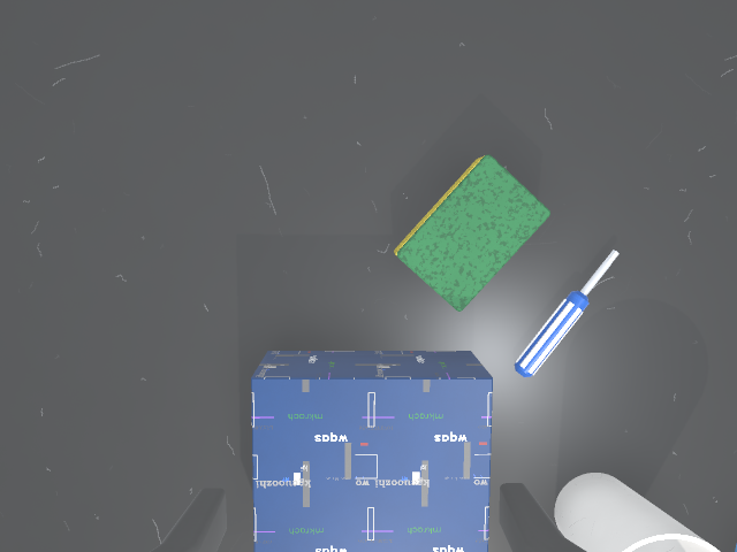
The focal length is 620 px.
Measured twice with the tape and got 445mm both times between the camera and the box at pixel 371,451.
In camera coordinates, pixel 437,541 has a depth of 453mm.
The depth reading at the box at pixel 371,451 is 445mm.
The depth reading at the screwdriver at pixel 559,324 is 508mm.
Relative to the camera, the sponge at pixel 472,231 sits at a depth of 476mm.
